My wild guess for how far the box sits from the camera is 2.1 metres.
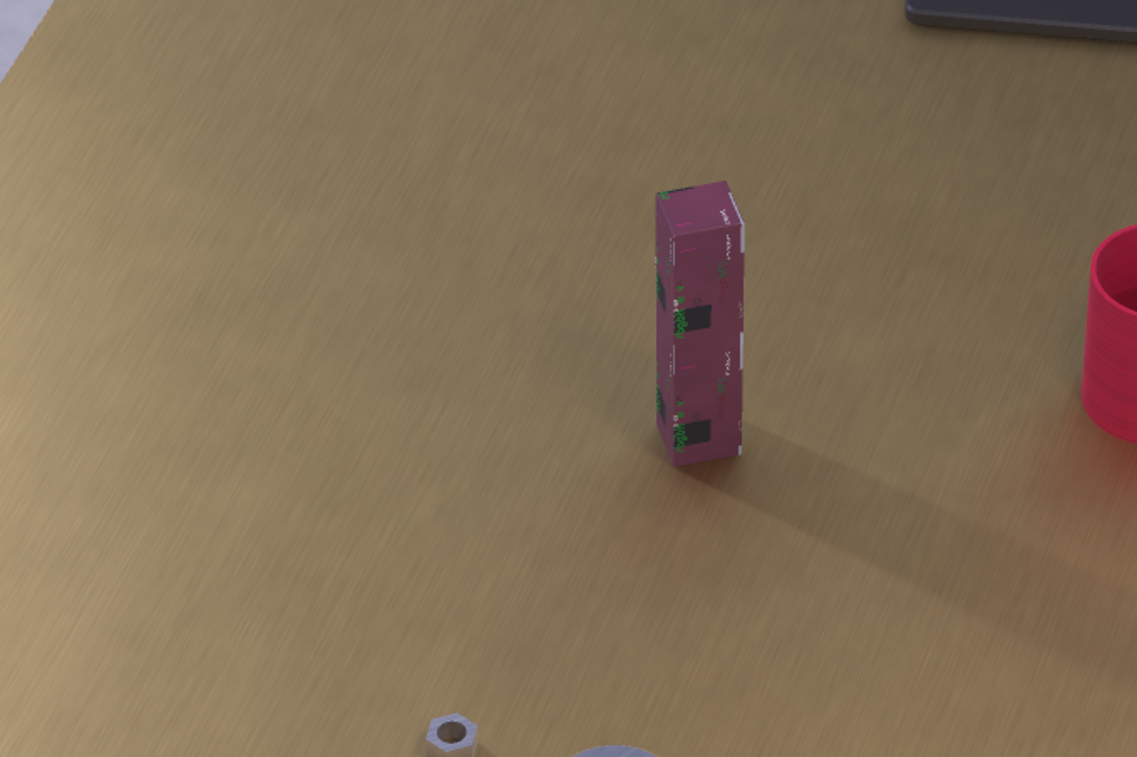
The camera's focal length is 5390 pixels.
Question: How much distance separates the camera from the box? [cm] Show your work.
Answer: Actual size ~ 4.8 cm
Edges: (657, 324), (742, 324)
Size in the image = 742 - 657 = 85 px
Depth = focal length * actual size / size in the image = 5390 * 4.8 / 85 = 304.4 cm
